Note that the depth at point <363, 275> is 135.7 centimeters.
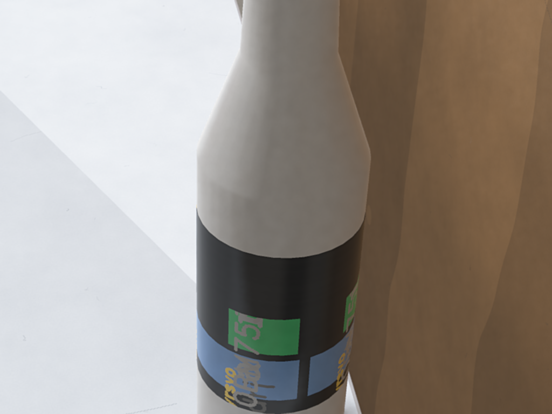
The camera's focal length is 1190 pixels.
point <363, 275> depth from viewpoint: 135.7 centimeters
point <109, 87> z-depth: 89.3 centimeters
